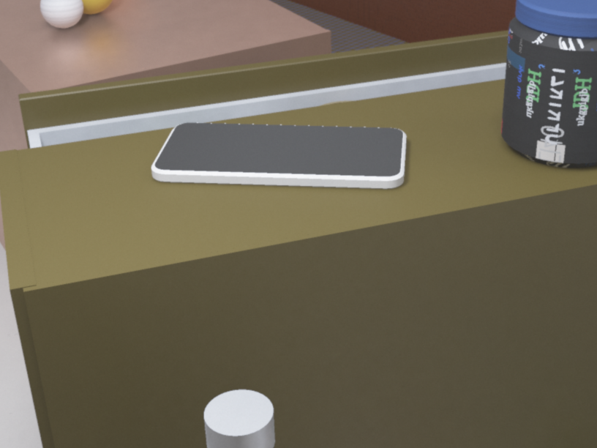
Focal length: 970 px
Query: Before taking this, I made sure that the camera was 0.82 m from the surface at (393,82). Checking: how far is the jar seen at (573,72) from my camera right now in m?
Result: 0.547 m
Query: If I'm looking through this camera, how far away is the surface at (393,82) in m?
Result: 0.82 m
